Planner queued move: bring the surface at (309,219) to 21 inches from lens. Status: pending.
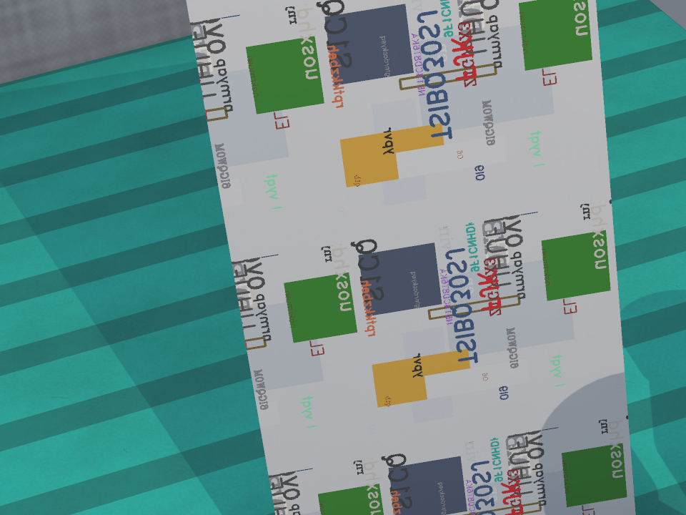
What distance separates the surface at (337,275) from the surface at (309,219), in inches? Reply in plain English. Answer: Measured in 3D, the distance from the surface at (337,275) to the surface at (309,219) is 0.7 inches.
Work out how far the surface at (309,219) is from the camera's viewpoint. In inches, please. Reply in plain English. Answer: The surface at (309,219) has a depth from the camera of 22 inches.
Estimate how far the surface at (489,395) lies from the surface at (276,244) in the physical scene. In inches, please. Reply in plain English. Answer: From the surface at (276,244) to the surface at (489,395) it is 2.8 inches.
